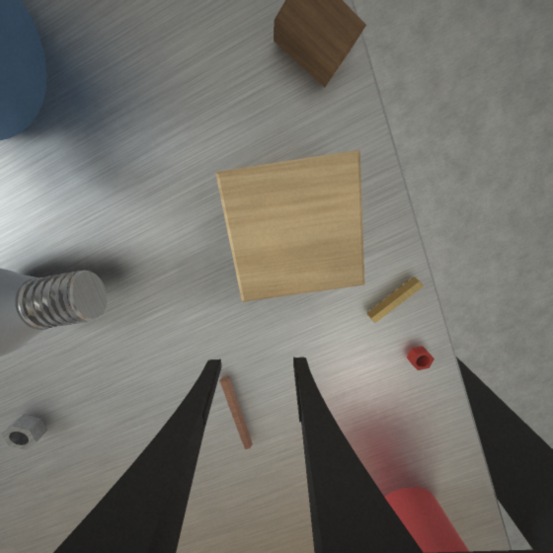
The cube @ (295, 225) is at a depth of 10 cm.
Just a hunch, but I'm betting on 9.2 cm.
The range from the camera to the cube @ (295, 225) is 10 cm.
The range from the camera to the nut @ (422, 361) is 18 cm.
